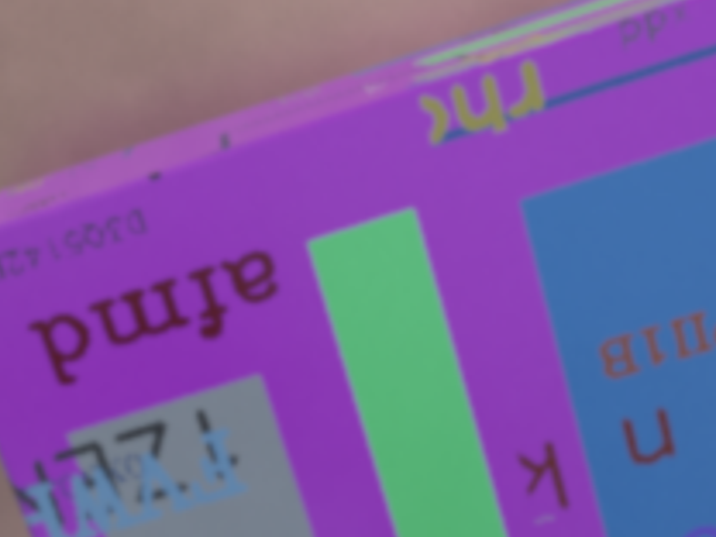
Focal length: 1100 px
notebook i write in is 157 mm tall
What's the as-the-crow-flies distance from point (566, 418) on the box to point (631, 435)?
10 mm
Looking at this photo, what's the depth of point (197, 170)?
148 mm
